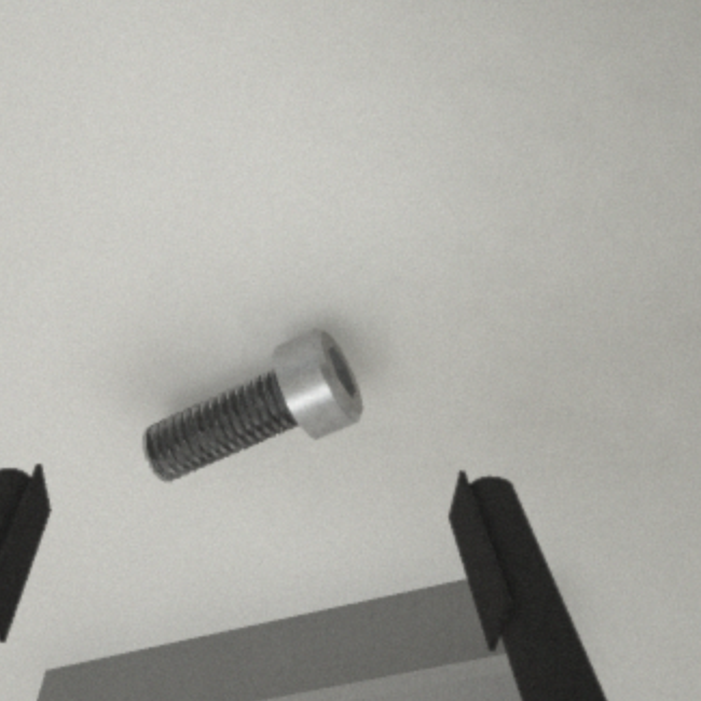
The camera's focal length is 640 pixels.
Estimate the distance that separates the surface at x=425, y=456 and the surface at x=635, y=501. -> Somewhere around 5.1 centimetres.
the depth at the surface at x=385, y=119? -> Around 10 centimetres.
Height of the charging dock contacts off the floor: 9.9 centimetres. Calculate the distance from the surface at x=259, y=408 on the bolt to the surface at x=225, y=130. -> The distance is about 4.9 centimetres.
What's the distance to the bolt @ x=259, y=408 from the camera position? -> 11.6 centimetres.
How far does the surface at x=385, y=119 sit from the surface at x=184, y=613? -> About 13.9 centimetres, straight-line.
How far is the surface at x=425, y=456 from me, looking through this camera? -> I'd estimate 14.7 centimetres.
